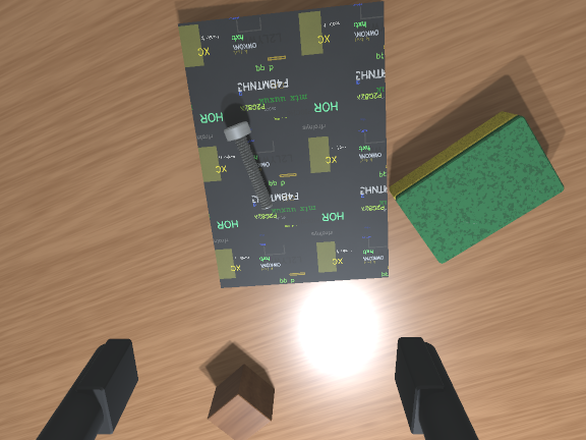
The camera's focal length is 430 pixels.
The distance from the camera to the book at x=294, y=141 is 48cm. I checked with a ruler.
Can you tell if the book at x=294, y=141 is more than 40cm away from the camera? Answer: Yes.
